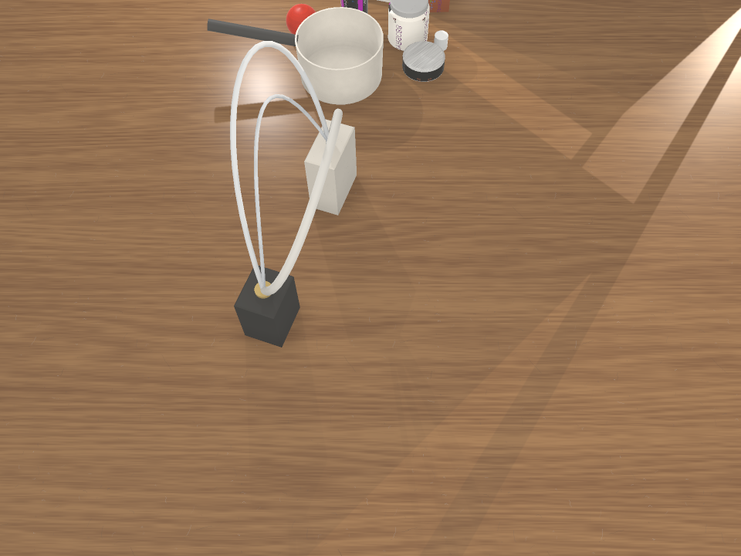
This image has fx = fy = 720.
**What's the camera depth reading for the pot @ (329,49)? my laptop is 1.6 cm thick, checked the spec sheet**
approx. 150 cm

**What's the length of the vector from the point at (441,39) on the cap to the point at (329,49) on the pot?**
approx. 23 cm

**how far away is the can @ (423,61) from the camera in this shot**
approx. 144 cm

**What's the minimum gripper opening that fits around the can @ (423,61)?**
approx. 8 cm

